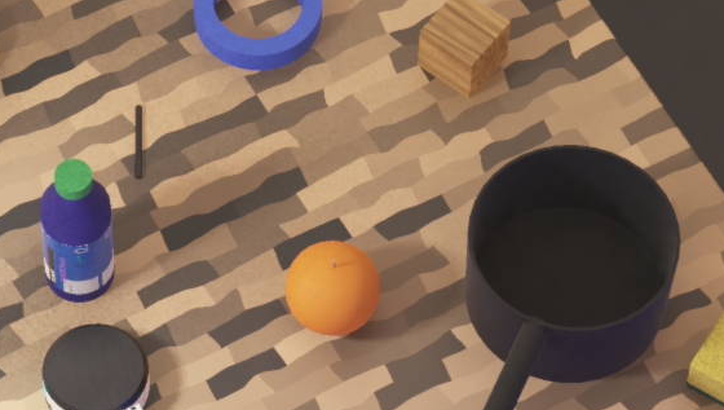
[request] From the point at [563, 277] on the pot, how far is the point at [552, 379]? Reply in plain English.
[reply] Roughly 0.09 m in a straight line.
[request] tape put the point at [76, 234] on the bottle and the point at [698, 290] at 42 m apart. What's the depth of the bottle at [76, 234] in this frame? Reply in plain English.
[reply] Roughly 3.14 m from the viewpoint.
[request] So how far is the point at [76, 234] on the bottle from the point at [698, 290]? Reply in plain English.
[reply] About 0.52 m, going by the photo. Is 42 m a typo?
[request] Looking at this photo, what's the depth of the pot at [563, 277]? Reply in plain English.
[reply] 3.25 m.
